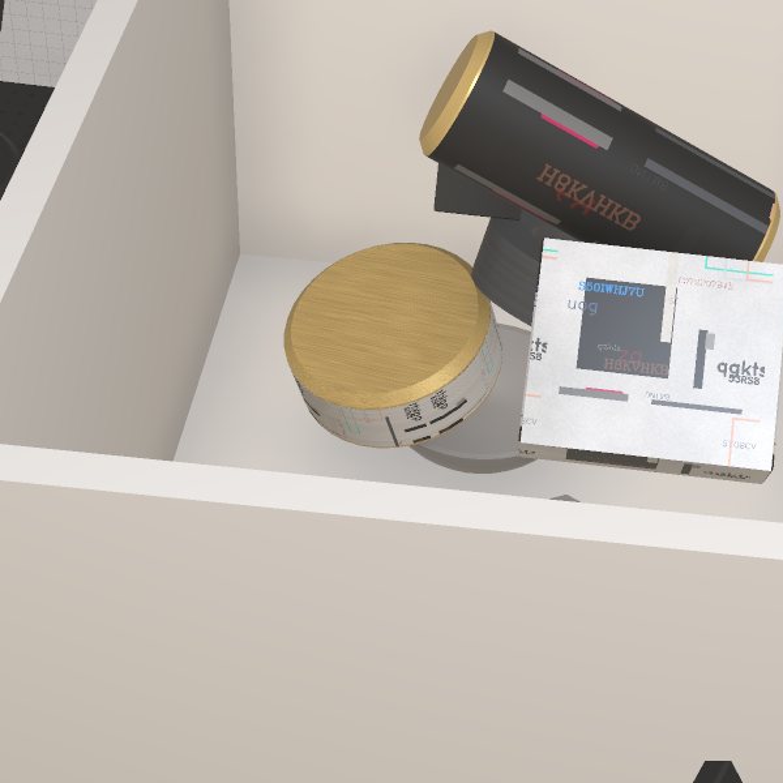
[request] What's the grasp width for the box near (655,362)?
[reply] Close to 9.1 cm.
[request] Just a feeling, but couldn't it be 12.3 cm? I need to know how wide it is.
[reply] I'd say 9.1 cm.
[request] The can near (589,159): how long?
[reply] 13.5 cm.
